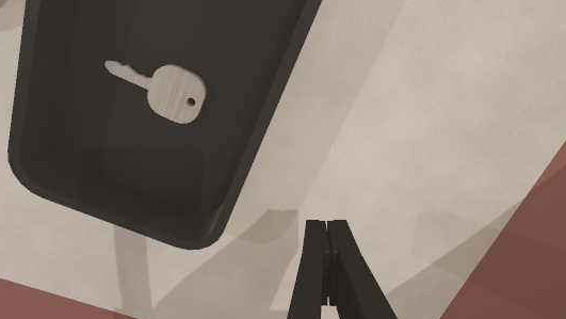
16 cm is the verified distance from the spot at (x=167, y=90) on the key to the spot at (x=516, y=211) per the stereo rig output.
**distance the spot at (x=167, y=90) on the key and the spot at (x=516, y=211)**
16 cm

